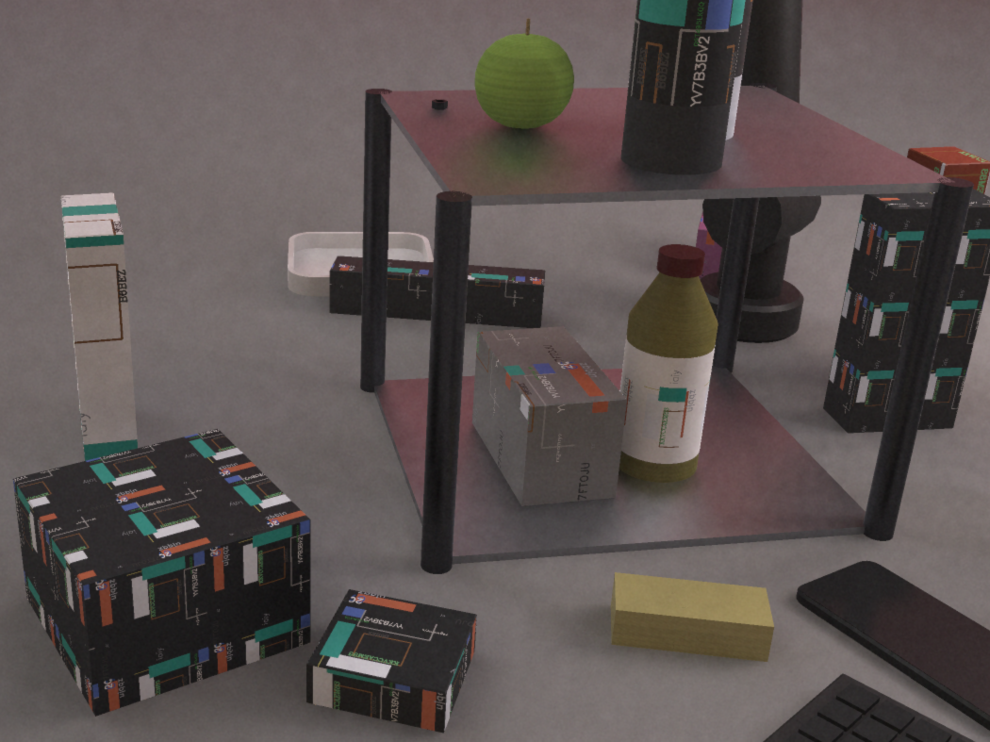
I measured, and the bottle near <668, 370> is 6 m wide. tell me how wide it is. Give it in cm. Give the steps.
6 m can't be right, so I'll go by the picture.
Distance ~ 85.0 cm
Edges: (624, 357), (711, 368)
Span in pixels = sqrt((711 - 624)**2 + (368 - 357)**2) = 88 px
Focal length ~ 1260 px
Physical span = distance * span in pixels / focal length = 85.0 * 88 / 1260 = 5.9 cm
